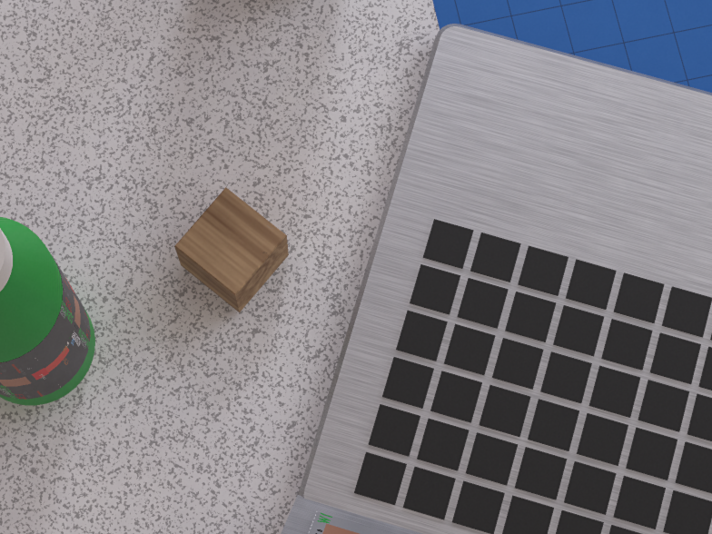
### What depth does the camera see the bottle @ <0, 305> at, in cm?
55.1 centimeters.

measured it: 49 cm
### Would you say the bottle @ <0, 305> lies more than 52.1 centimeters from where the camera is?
Nope.

